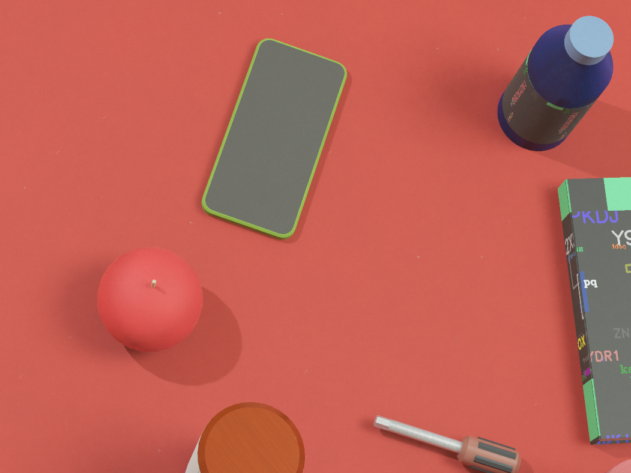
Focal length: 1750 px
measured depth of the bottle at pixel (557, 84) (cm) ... 119
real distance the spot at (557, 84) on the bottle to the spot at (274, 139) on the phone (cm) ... 21
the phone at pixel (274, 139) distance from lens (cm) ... 125
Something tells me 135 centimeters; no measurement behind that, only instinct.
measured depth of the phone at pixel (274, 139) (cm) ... 125
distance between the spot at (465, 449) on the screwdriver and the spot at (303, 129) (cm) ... 26
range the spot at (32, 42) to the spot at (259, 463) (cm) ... 38
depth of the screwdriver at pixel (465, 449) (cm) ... 119
